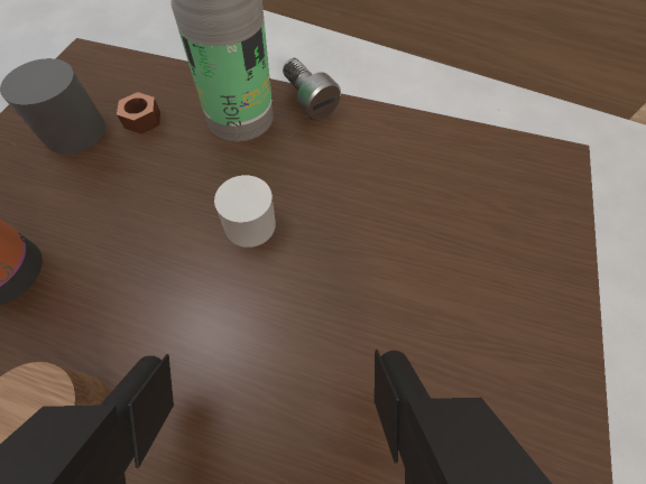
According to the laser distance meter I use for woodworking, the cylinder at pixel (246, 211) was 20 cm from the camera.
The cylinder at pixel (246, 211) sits 20 cm from the camera.
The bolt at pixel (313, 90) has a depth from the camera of 25.2 cm.
